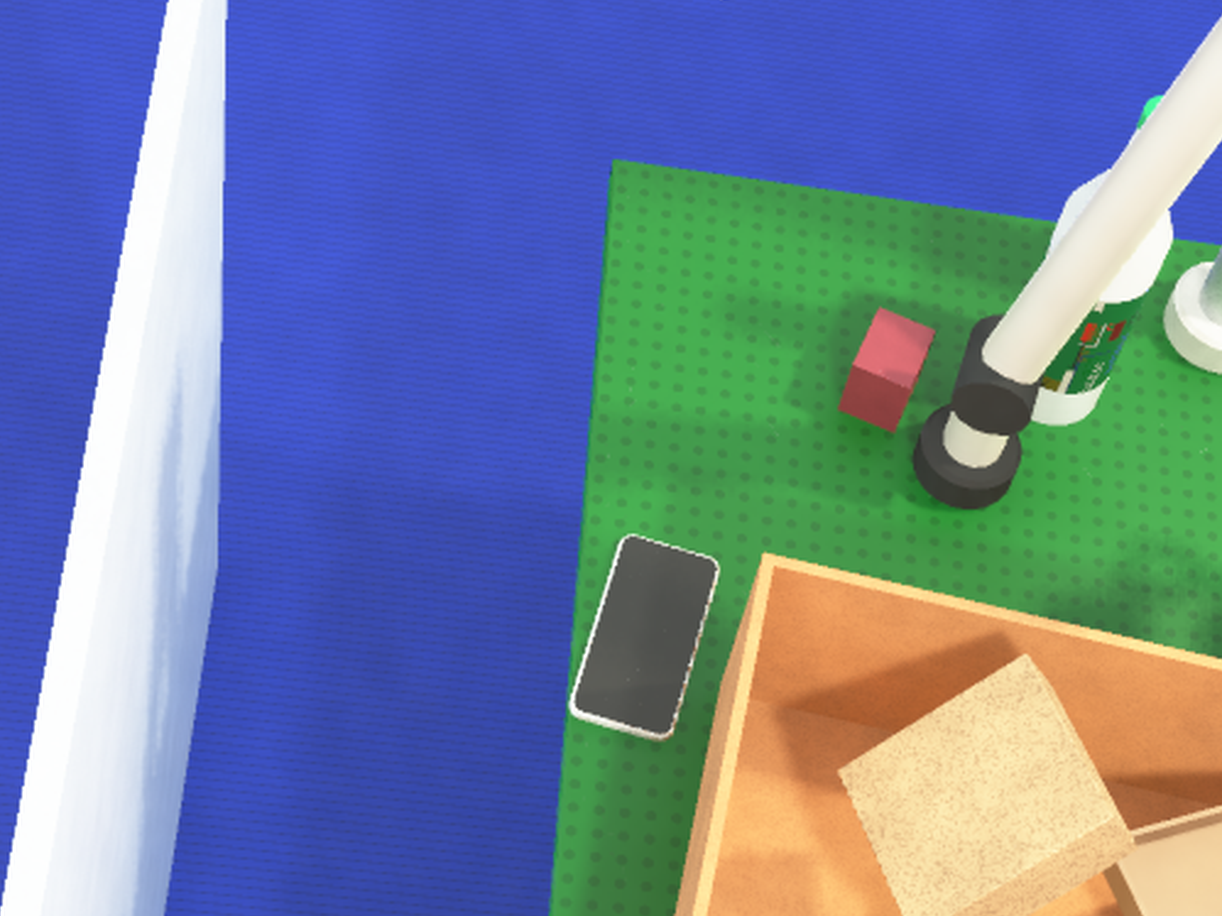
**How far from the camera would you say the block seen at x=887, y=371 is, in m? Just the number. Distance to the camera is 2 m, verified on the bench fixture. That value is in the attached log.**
2

